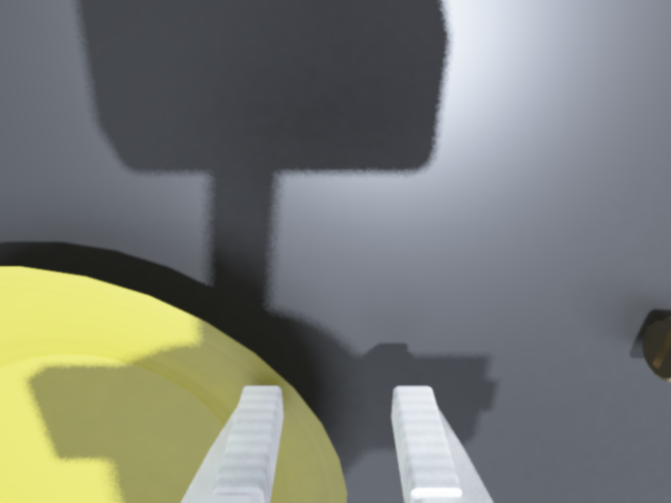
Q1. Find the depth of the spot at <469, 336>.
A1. It's roughly 10.8 cm from the lens.

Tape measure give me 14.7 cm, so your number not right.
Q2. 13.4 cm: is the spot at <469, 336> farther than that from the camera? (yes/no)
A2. yes

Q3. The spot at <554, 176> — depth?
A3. The camera is 12.4 cm from the spot at <554, 176>.

